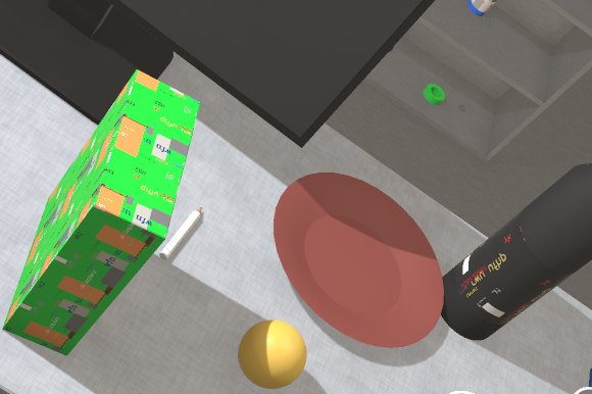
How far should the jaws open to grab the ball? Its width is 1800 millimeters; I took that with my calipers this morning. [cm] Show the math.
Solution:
1800 millimeters can't be right, so I'll go by the picture.
Depth ≈ 114.6 cm
Edge pixels: (248, 378), (296, 330)
Apparent size = sqrt((296 - 248)^2 + (378 - 330)^2) = 68 px
Focal length ≈ 1200 px
True size = depth * apparent size / focal length = 114.6 * 68 / 1200 = 6.5 cm
